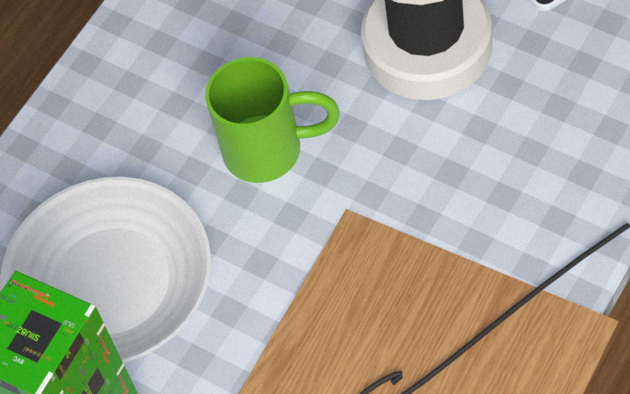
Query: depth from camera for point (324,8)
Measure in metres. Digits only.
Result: 1.51
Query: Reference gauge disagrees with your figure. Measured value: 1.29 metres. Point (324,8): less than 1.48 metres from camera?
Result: yes
